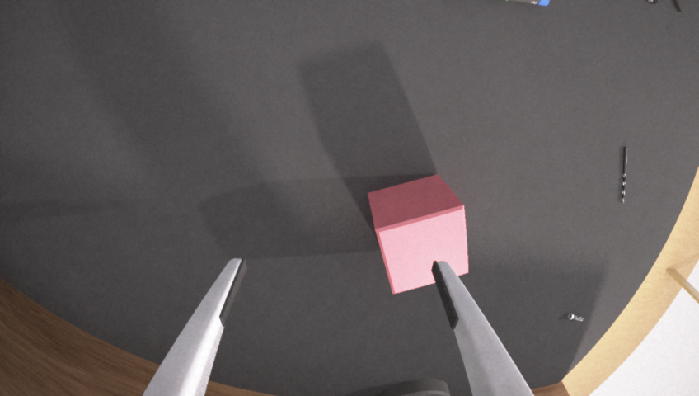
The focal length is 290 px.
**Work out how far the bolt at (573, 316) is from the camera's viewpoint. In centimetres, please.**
24.2cm

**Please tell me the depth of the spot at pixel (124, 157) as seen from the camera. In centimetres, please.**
15.9cm

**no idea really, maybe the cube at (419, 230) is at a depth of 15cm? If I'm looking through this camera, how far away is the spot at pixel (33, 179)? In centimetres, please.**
15.9cm

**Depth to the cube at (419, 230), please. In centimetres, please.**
13.7cm

